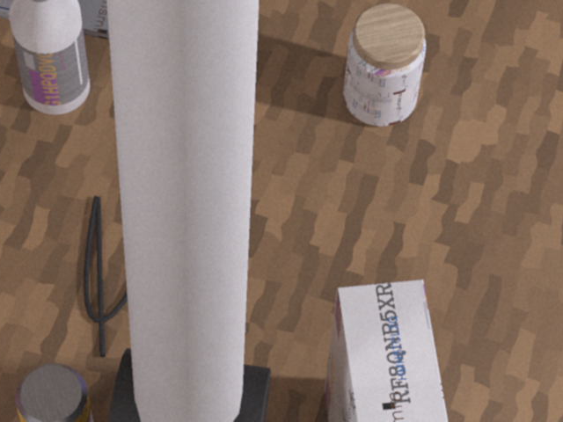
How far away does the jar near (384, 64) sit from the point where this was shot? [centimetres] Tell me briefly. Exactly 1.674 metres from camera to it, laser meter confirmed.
167.4 cm from the camera.

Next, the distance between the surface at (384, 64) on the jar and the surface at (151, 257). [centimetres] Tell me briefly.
58.2 cm

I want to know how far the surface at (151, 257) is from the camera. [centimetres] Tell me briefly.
The depth is 114.7 cm.

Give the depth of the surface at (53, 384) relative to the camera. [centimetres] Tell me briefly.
Depth: 147.3 cm.

